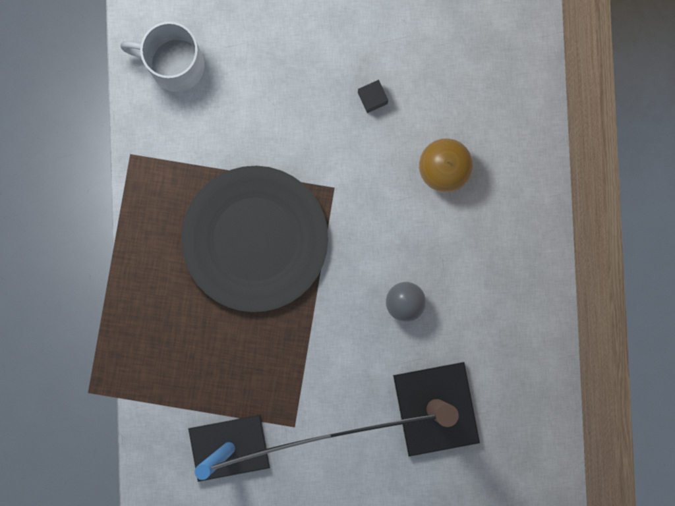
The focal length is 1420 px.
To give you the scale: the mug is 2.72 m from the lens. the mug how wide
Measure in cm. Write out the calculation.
Distance from the camera ≈ 272.0 cm, as given
Endpoints: (147, 32), (198, 80)
Size in the image = √((198 - 147)² + (80 - 32)²) = 70 px
Actual size = distance from the camera × size in the image / focal length = 272.0 × 70 / 1420 = 13.4 cm
